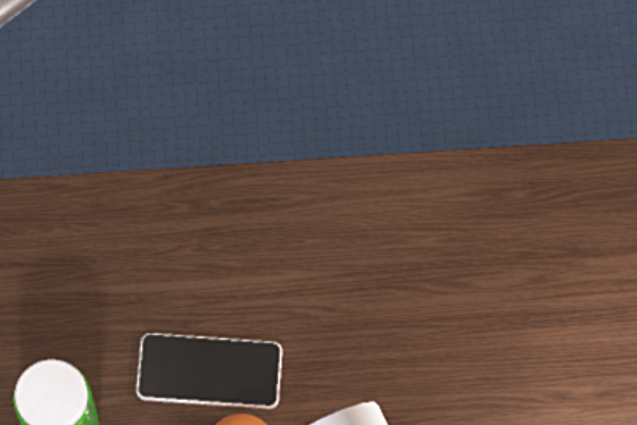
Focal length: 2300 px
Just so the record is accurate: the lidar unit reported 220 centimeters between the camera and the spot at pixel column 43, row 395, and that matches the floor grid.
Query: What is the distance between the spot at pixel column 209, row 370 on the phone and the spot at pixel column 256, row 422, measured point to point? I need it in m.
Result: 0.09
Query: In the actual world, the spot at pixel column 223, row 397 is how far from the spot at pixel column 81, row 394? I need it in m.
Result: 0.19
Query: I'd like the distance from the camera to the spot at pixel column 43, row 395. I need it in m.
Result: 2.2
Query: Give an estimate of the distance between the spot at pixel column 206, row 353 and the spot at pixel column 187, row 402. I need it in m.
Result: 0.05
